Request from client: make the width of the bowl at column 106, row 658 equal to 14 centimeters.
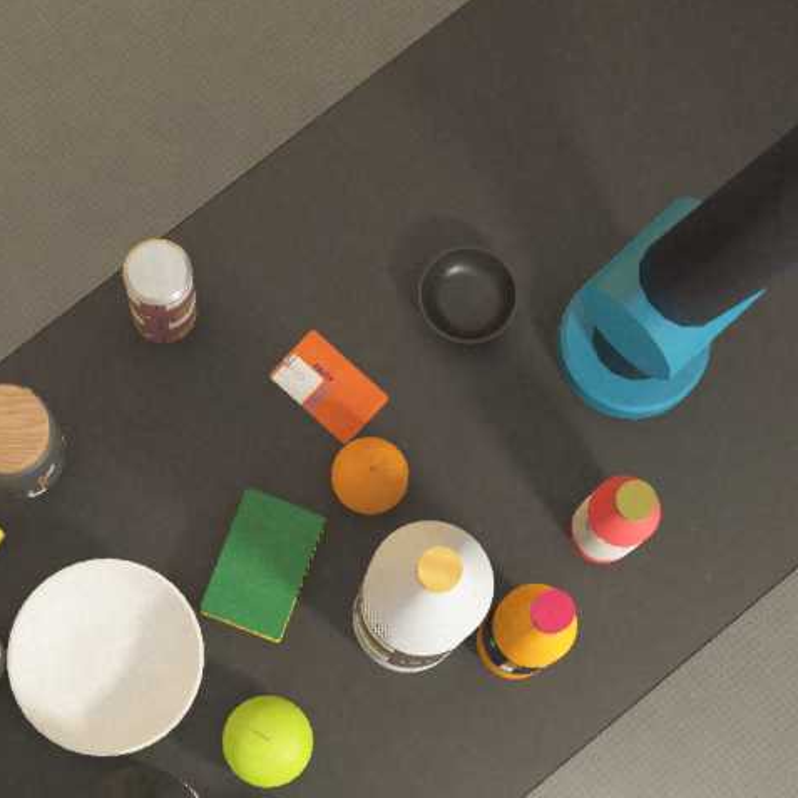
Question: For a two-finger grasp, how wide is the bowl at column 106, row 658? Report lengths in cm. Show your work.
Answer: Depth: about 164.9 cm
Edge pixels: (35, 726), (175, 587)
Span in the image = sqrt((175 - 35)^2 + (726 - 587)^2) = 197 px
Focal length: about 2110 px
True span = depth * span in the image / focal length = 164.9 * 197 / 2110 = 15.4 cm
